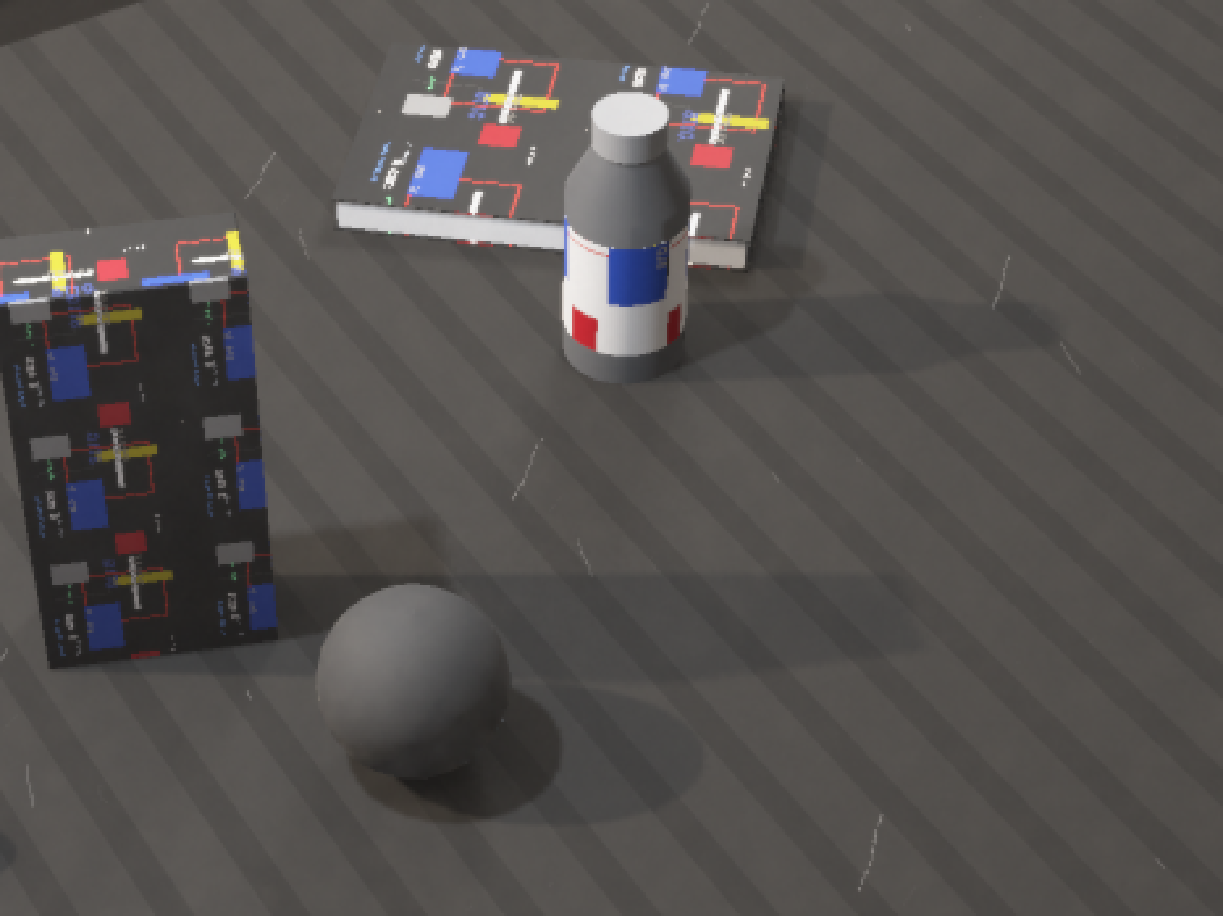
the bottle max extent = 0.12 meters
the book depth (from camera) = 1.31 meters
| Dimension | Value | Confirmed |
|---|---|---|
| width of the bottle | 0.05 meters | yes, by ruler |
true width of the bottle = 0.05 meters
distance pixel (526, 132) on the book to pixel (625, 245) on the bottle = 0.17 meters
